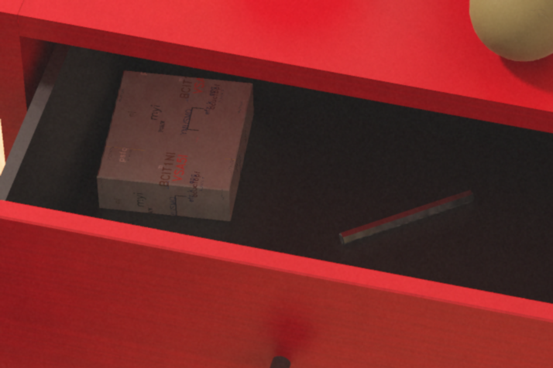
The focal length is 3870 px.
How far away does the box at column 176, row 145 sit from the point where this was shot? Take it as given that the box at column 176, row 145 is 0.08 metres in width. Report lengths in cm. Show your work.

True size = 8.0 cm (given)
Endpoints: (107, 138), (245, 152)
Size in pixels = √((245 - 107)² + (152 - 138)²) = 139 px
Depth = focal length × true size / size in pixels = 3870 × 8.0 / 139 = 222.7 cm
